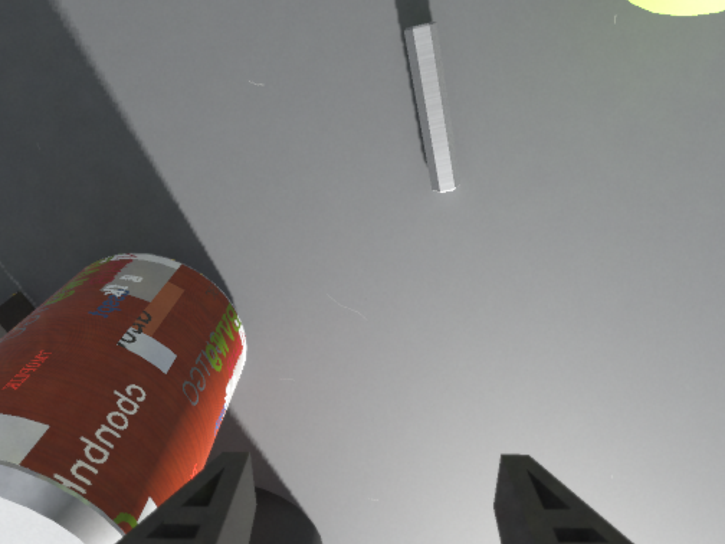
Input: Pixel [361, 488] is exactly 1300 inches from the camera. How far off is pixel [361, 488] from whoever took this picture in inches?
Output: It looks closer to 9.9 inches, so I'd double-check that 1300 inches.
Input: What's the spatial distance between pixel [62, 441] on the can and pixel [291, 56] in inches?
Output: I'd say 5 inches.
